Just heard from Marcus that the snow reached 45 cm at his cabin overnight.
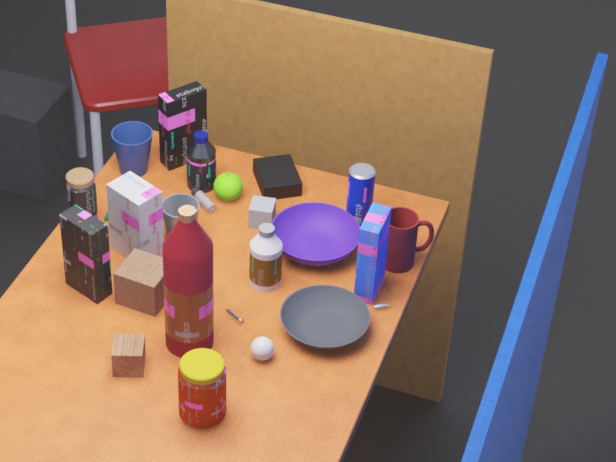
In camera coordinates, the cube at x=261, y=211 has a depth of 268 cm.
